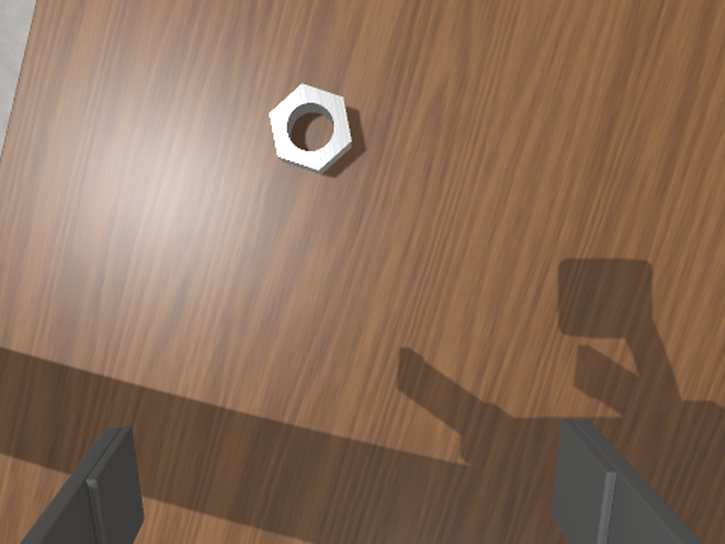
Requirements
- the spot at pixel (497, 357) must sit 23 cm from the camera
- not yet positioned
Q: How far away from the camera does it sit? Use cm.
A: Estimated at 29.1 cm.
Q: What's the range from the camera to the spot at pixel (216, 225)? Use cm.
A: It's about 28 cm away.
